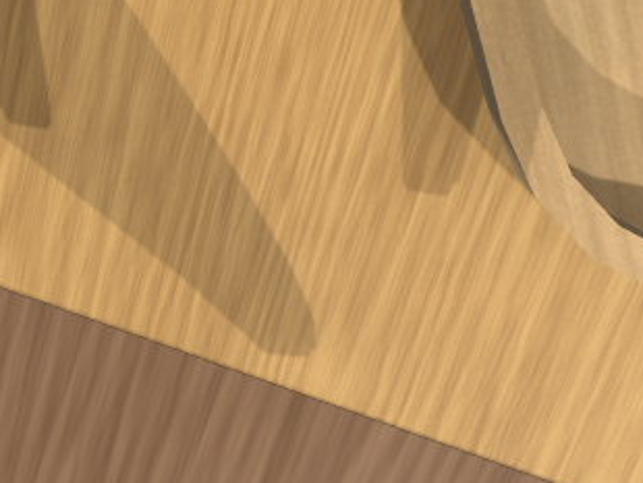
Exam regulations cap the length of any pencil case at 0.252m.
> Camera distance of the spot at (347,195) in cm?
13
